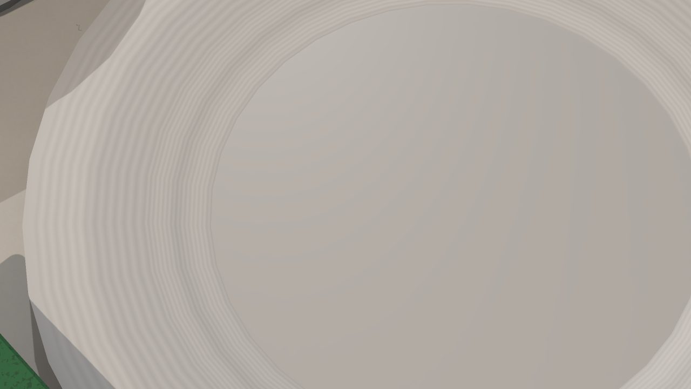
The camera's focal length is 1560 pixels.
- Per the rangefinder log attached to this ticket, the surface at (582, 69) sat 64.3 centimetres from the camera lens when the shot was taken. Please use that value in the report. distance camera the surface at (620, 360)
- 58.1 centimetres.
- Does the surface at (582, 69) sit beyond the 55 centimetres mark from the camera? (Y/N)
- Y.
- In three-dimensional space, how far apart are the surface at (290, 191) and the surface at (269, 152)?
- 2 centimetres.
